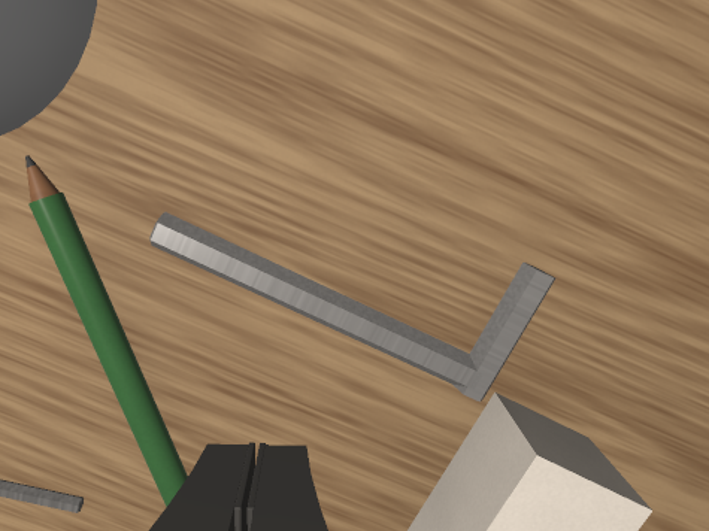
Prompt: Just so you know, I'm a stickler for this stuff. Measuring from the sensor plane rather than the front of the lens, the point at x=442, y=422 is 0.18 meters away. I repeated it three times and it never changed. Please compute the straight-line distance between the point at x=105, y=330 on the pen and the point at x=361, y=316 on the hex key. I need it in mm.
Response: 72 millimetres

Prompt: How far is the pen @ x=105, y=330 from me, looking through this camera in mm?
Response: That's 158 millimetres.

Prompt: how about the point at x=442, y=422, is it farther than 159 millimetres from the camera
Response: Yep.

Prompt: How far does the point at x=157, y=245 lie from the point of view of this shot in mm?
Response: Depth: 156 millimetres.

